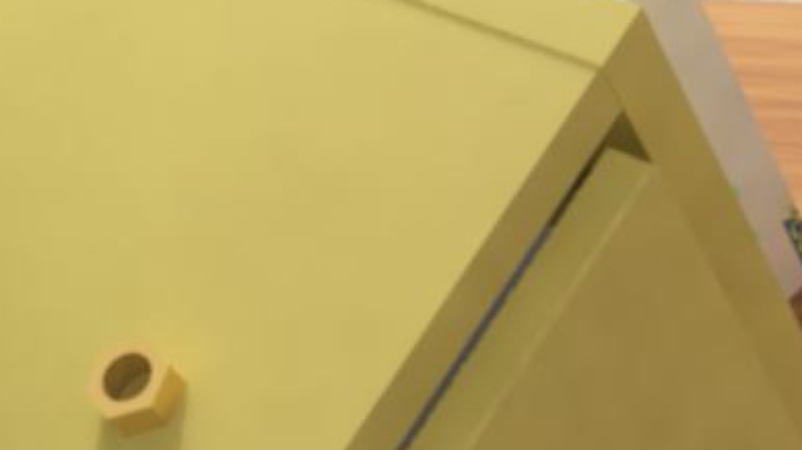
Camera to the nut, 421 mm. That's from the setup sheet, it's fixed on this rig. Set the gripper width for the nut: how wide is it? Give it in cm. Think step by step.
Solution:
Depth = 42.1 cm (as stated)
Edge pixels: (103, 350), (168, 424)
Size in pixels = √((168 - 103)² + (424 - 350)²) = 98 px
Focal length ≈ 2730 px
True size = depth · size in pixels / focal length = 42.1 · 98 / 2730 = 1.5 cm
